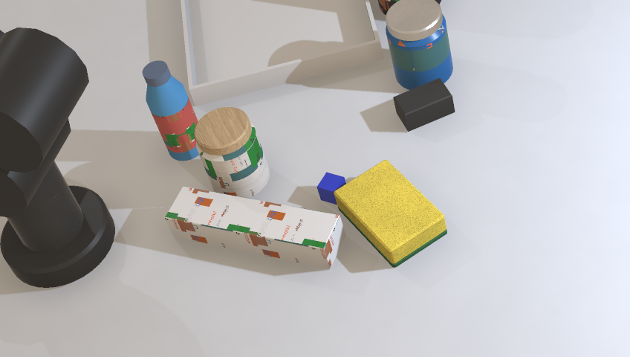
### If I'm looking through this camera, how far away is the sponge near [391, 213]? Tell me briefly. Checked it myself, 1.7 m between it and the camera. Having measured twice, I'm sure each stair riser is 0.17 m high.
1.7 m, as you mentioned.

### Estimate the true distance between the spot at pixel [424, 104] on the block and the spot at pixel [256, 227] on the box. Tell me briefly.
Straight line: 0.338 m.

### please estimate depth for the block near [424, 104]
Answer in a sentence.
That's 1.833 m.

